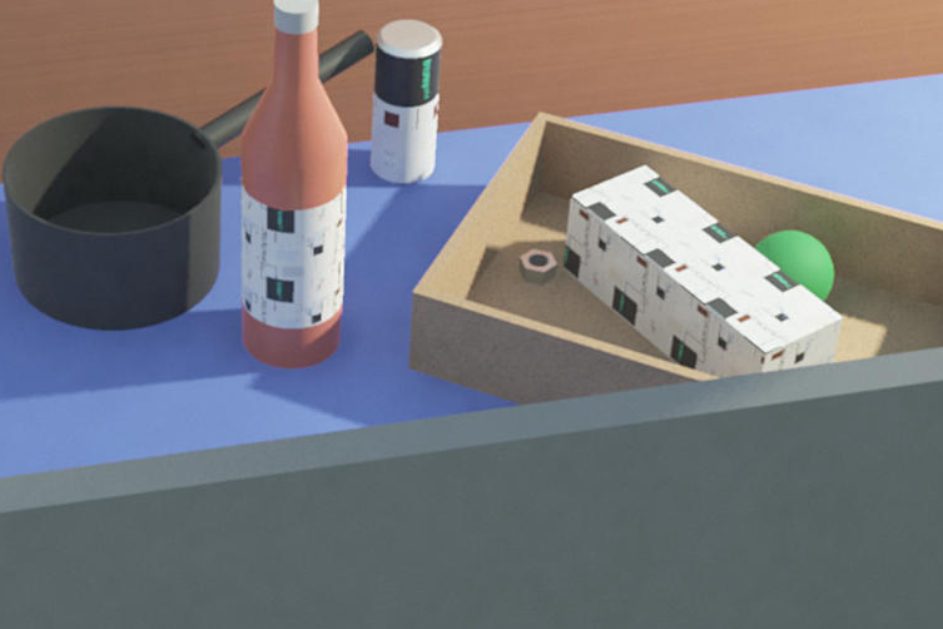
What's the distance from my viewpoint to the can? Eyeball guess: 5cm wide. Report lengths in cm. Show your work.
Real size ≈ 5.1 cm
Edge pixels: (373, 100), (436, 104)
Size in pixels = √((436 - 373)² + (104 - 100)²) = 63 px
Focal length ≈ 2270 px
Depth = focal length × real size / size in pixels = 2270 × 5.1 / 63 = 183.8 cm
